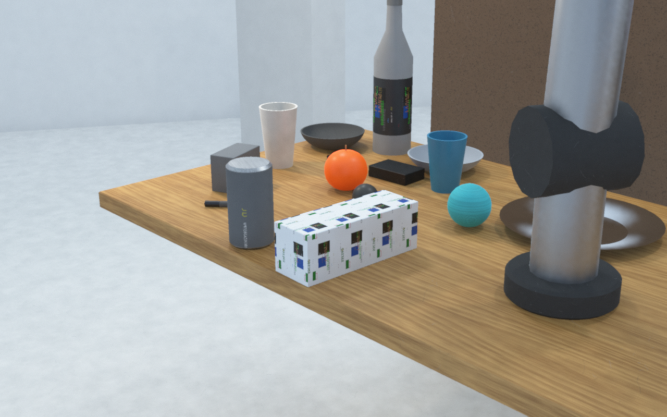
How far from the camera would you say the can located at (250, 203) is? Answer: 120.5 cm.
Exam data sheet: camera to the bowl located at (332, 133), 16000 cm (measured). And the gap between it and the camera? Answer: It looks closer to 178.8 cm, so I'd double-check that 16000 cm.
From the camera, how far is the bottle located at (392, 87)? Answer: 163.6 cm.
